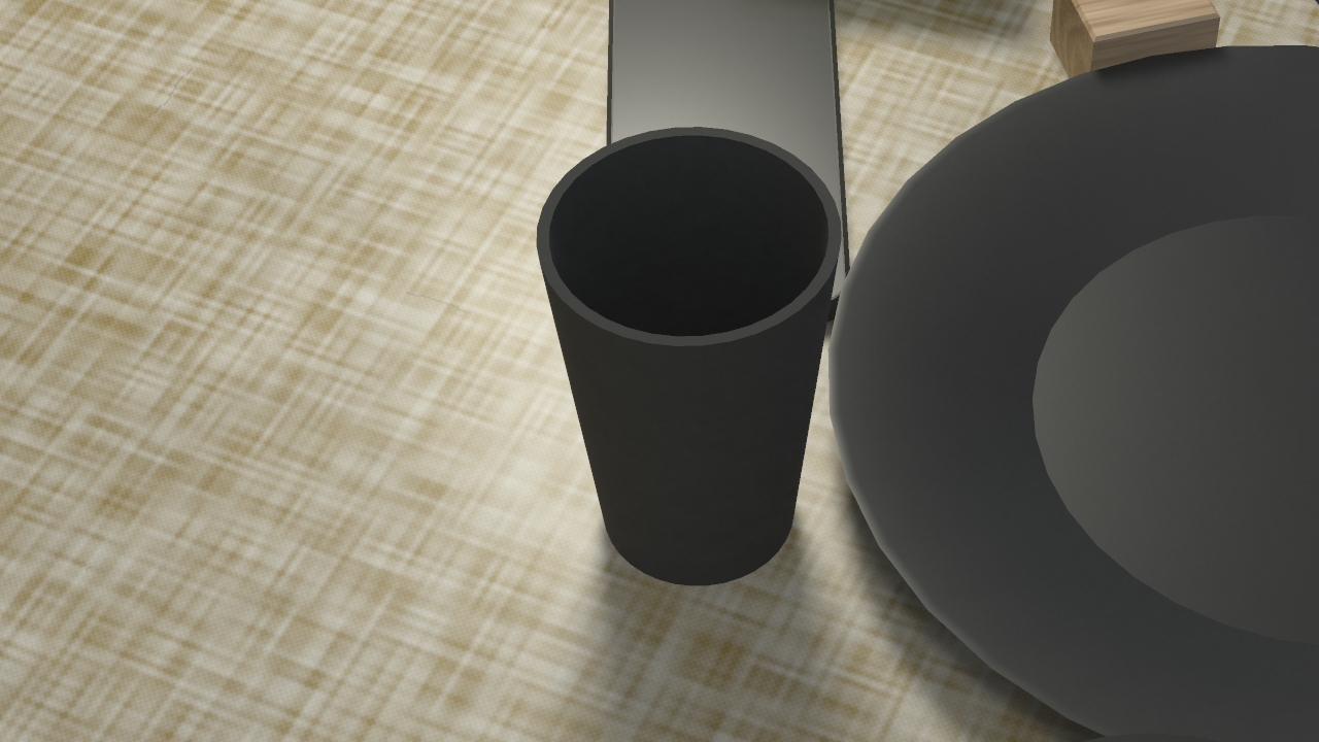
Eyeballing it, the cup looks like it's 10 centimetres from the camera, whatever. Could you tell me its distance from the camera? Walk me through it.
Physical span ~ 6.5 cm
Edge pixels: (570, 385), (827, 322)
Apparent span = sqrt((827 - 570)**2 + (385 - 322)**2) = 265 px
Focal length ~ 2760 px
Distance = focal length * physical span / apparent span = 2760 * 6.5 / 265 = 67.7 cm
